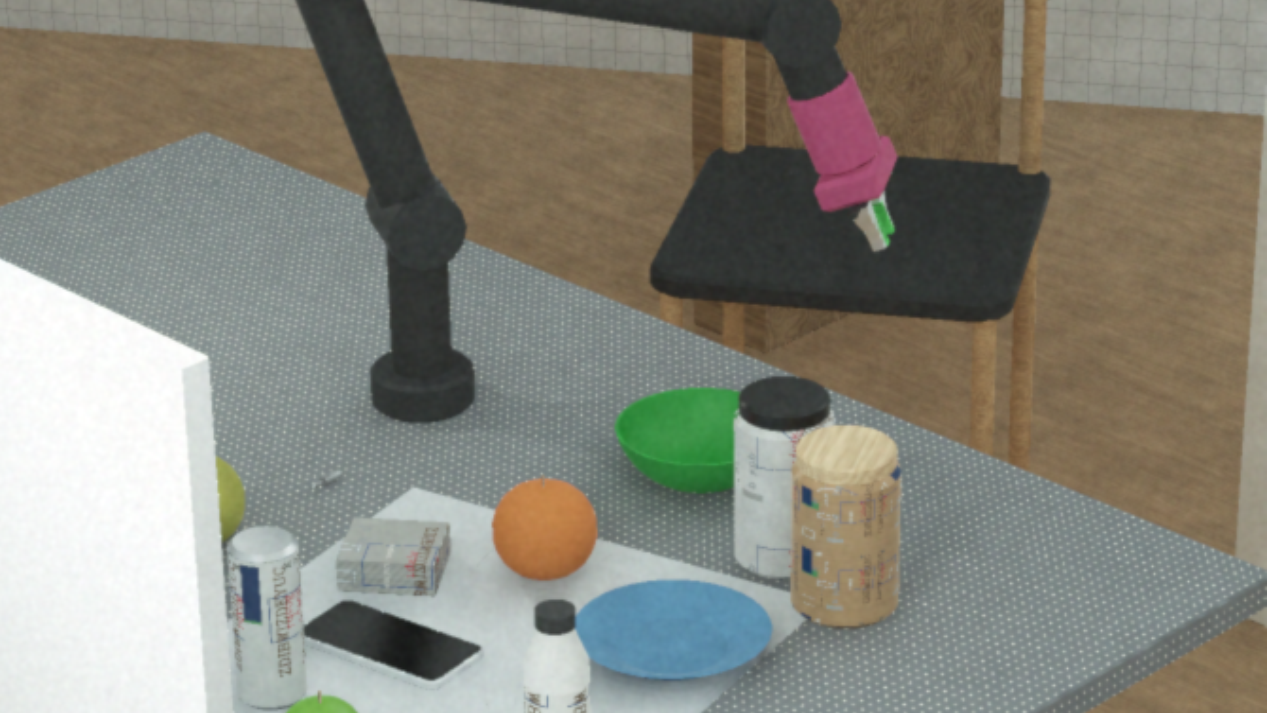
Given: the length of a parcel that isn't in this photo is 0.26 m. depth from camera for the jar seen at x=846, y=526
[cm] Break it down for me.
Real size ≈ 15.7 cm
Endpoints: (843, 628), (847, 426)
Apparent size = √((847 - 843)² + (628 - 426)²) = 202 px
Focal length ≈ 4000 px
Depth = focal length × real size / apparent size = 4000 × 15.7 / 202 = 310.9 cm
